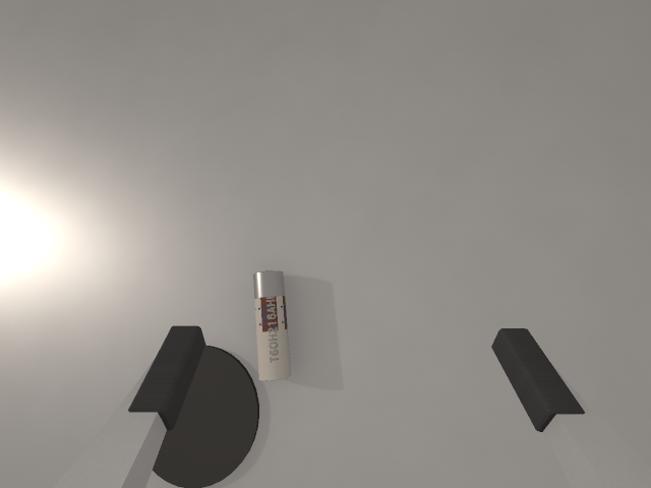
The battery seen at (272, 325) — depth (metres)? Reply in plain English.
Somewhere near 0.206 meters.
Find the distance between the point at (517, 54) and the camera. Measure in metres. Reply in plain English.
It's roughly 0.245 meters from the lens.
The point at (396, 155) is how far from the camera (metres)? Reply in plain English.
0.241 meters from the camera.
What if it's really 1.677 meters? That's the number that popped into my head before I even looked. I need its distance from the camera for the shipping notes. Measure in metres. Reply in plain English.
Roughly 0.241 meters from the viewpoint.
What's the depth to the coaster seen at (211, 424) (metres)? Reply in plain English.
0.215 meters.
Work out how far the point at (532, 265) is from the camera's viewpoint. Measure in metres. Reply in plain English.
Looks like 0.212 meters.
